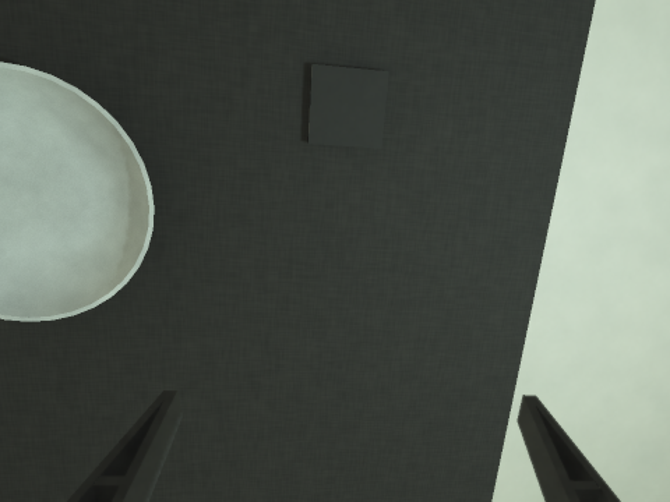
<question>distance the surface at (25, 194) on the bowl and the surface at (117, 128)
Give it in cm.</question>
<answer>9</answer>
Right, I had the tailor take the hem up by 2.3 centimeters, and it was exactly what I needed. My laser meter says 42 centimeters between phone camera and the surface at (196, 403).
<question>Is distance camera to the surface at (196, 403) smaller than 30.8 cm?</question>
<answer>nope</answer>
